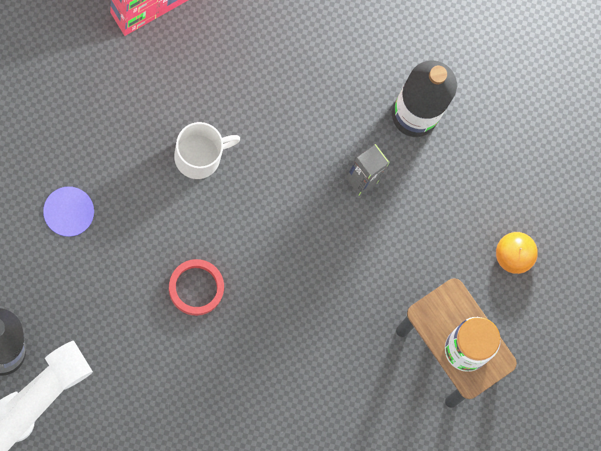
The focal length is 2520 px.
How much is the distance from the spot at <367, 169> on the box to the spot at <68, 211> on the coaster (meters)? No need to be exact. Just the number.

0.6

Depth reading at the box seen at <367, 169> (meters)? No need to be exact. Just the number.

4.5

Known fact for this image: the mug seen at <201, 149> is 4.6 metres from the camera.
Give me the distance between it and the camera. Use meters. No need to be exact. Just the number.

4.6

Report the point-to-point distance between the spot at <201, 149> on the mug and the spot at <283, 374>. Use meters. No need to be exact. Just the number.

0.4

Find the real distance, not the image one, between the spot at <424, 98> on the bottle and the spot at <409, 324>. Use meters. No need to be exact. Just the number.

0.4

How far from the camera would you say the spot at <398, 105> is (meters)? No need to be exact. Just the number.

4.6

